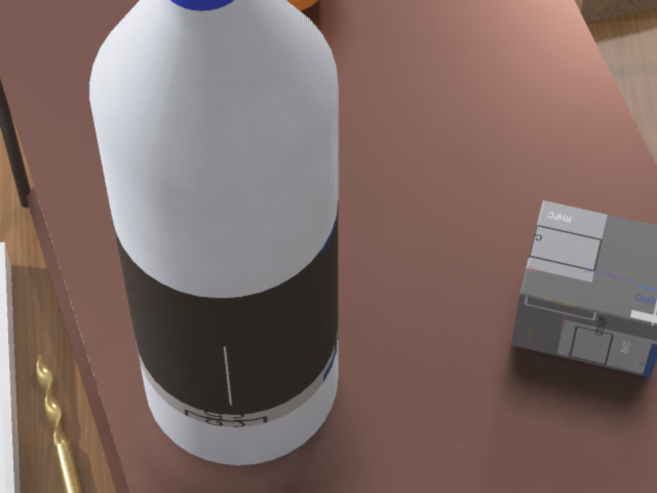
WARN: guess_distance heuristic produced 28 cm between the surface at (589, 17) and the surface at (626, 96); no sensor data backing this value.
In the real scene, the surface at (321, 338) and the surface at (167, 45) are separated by 20 cm, point to point.
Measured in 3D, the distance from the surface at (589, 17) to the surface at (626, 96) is 6 cm.
